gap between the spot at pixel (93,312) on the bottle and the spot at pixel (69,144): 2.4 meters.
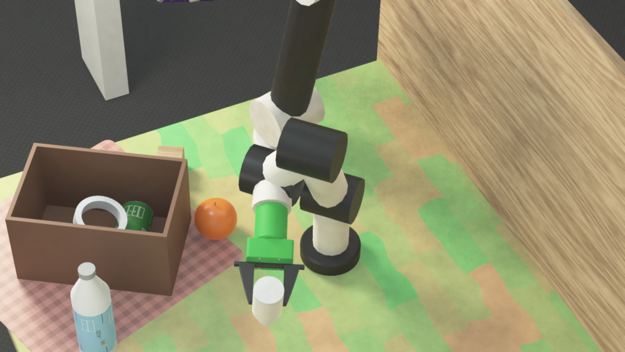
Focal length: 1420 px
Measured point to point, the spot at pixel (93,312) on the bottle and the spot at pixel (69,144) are 2.4 meters apart.
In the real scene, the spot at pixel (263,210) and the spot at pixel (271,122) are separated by 0.55 meters, point to point.
